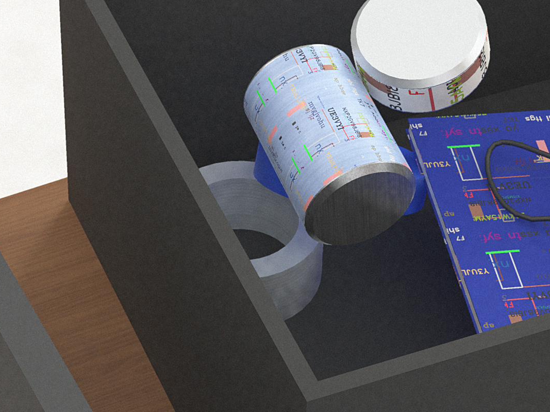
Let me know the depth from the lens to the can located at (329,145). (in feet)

5 ft

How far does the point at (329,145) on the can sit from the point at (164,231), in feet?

0.4 ft

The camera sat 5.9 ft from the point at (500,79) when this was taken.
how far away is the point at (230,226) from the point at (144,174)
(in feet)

0.4 ft

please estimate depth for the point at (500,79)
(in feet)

5.9 ft

